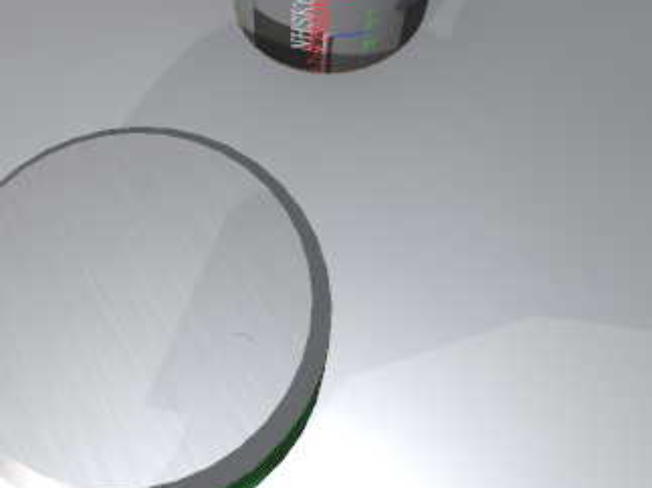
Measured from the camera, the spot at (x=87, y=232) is 171 mm away.
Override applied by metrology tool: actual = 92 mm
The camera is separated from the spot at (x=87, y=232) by 92 mm.
